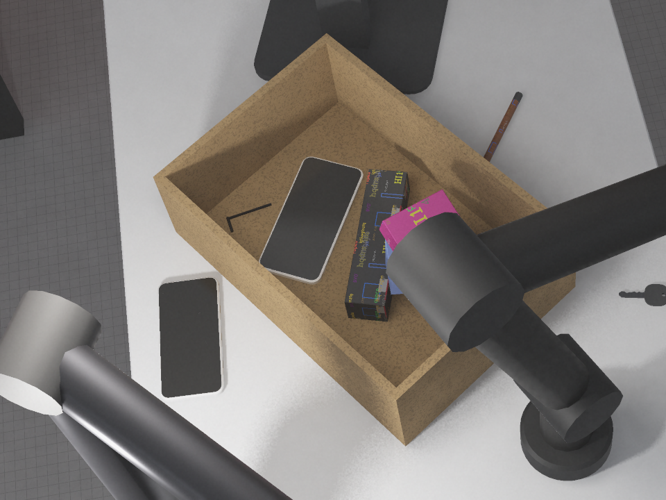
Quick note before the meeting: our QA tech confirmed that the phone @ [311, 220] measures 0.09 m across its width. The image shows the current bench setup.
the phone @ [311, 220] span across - 0.09 m.
